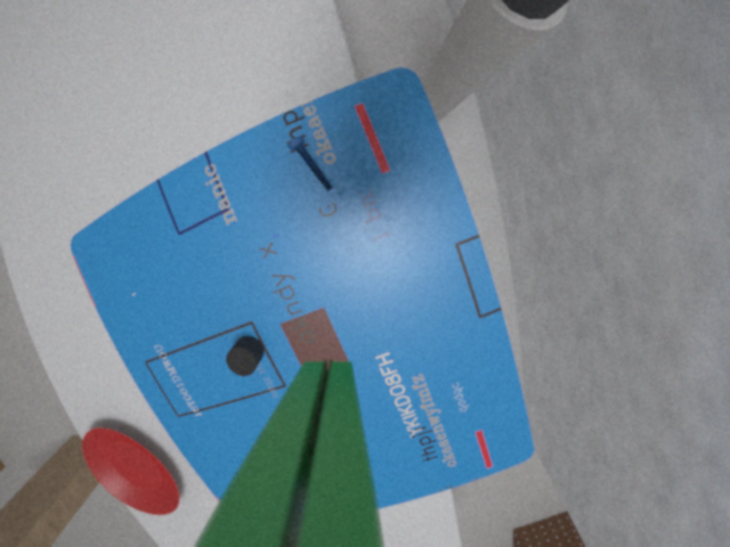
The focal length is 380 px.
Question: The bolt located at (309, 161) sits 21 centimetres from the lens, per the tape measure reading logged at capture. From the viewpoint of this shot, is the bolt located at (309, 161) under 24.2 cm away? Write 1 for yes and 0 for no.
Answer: 1

